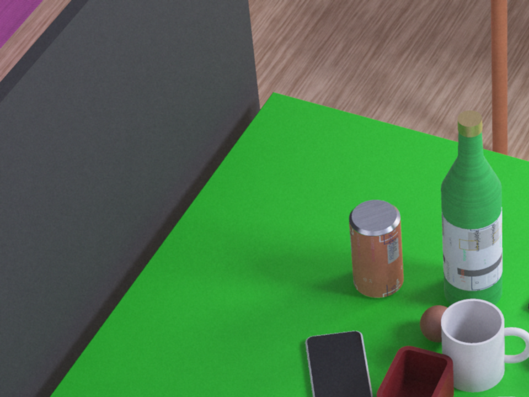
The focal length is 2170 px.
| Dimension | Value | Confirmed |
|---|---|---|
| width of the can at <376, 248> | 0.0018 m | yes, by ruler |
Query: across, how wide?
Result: It looks closer to 0.07 m, so I'd double-check that 0.0018 m.
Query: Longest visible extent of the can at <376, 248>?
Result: 0.13 m
